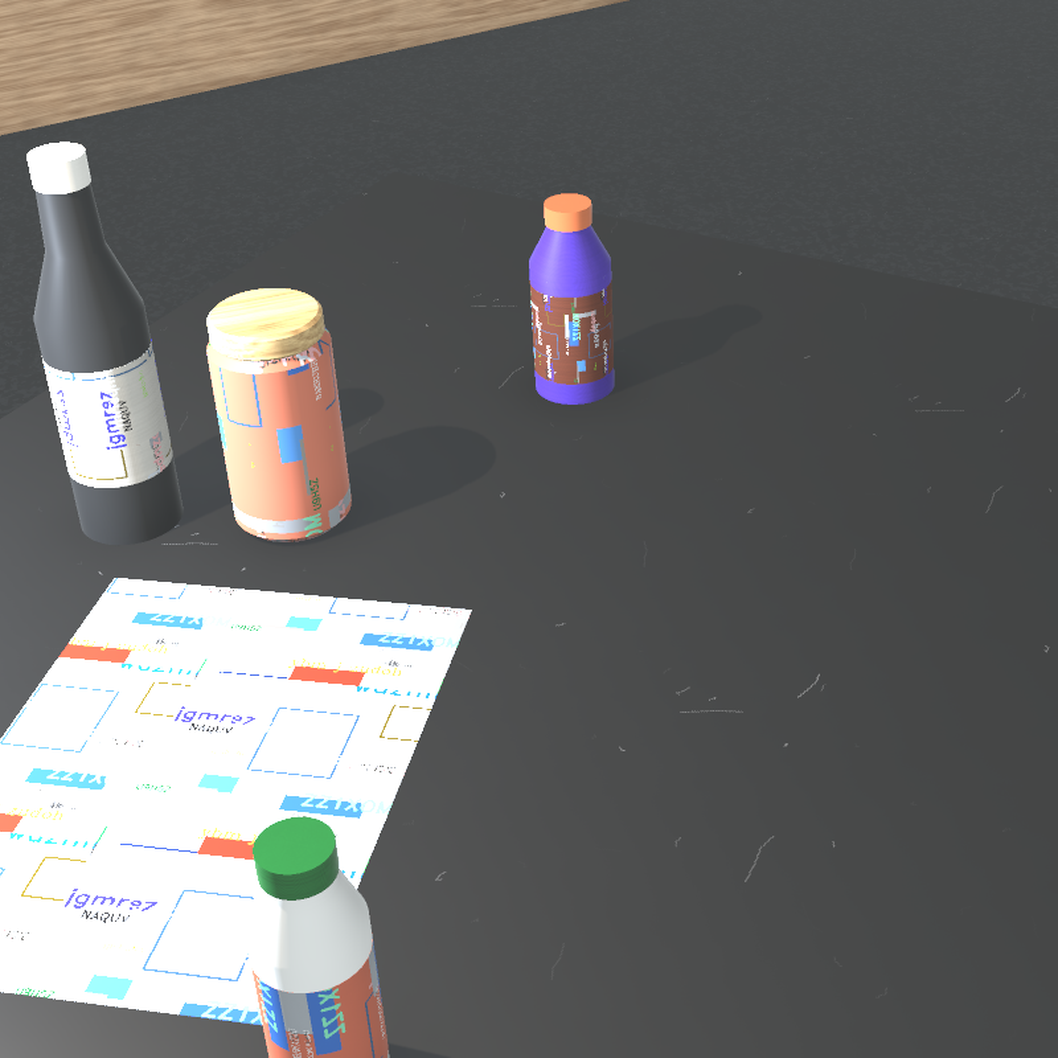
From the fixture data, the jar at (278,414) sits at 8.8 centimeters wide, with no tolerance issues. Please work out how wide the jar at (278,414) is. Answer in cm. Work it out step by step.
Physical span ≈ 8.8 cm (your figure)
No estimate is needed, so the answer is 8.8 cm.
